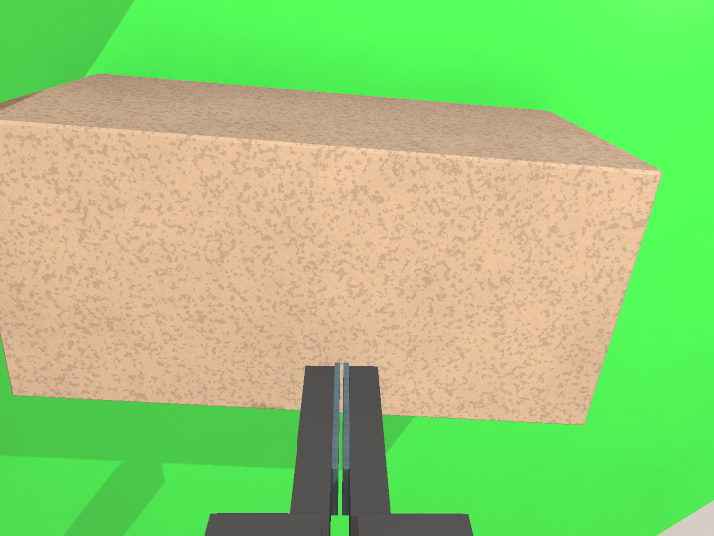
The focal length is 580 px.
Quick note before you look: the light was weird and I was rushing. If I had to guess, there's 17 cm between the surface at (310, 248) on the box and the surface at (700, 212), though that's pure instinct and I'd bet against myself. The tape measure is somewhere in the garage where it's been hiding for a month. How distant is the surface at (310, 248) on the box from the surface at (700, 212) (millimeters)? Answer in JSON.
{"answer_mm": 180}
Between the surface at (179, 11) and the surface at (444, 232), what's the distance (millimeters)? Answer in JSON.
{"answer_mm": 130}
